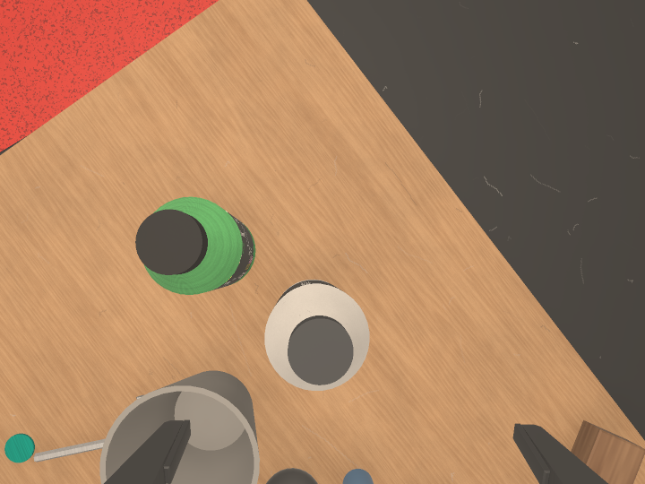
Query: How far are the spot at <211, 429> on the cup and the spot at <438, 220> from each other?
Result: about 225 millimetres
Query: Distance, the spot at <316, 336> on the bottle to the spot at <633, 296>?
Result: about 284 millimetres
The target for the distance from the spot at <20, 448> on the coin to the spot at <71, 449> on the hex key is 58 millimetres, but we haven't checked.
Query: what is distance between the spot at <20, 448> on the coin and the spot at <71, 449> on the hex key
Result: about 37 millimetres
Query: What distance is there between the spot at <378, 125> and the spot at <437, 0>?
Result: about 109 millimetres
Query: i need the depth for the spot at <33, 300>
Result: about 346 millimetres
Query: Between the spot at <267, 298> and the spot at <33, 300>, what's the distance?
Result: about 168 millimetres
